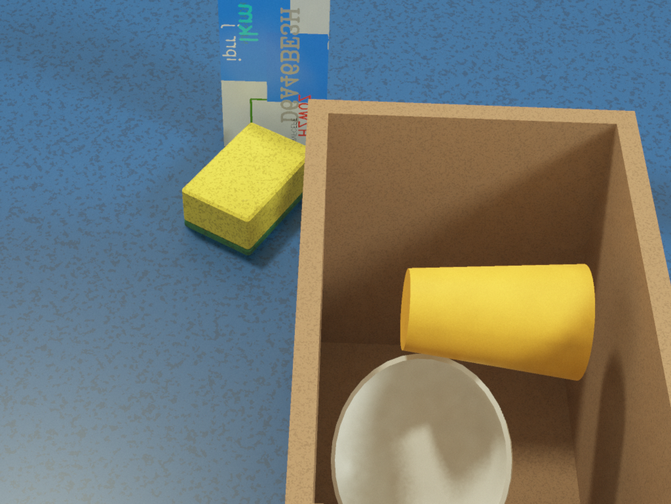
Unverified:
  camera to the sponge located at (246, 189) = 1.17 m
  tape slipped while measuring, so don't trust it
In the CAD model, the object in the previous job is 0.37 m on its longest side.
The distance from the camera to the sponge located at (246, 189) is 1 m.
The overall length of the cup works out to 0.11 m.
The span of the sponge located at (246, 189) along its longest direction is 0.1 m.
